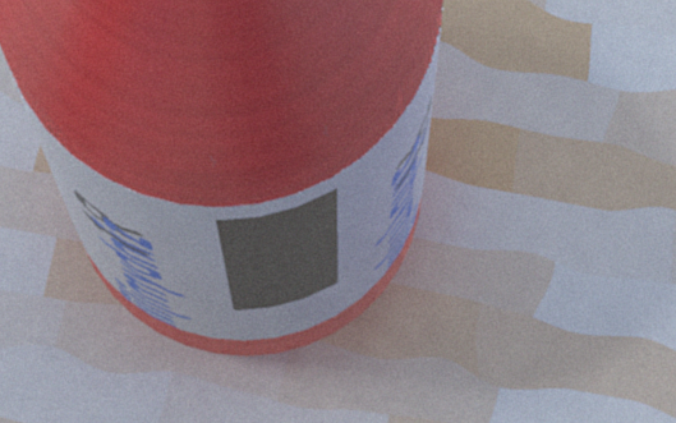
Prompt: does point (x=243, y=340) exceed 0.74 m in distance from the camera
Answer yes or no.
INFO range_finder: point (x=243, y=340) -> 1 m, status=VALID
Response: yes

